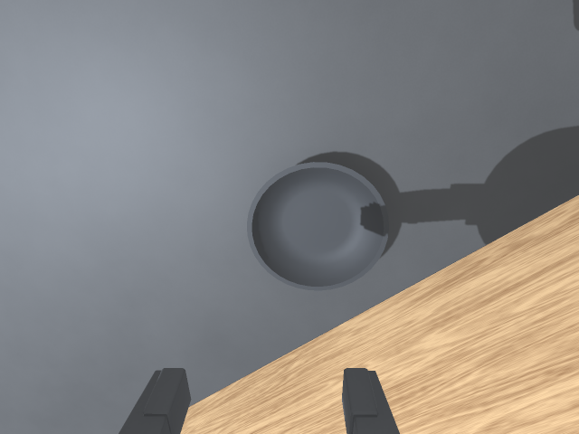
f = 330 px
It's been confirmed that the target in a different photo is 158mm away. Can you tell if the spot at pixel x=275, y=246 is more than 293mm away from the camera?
No
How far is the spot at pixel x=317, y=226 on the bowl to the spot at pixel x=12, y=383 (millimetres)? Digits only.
306
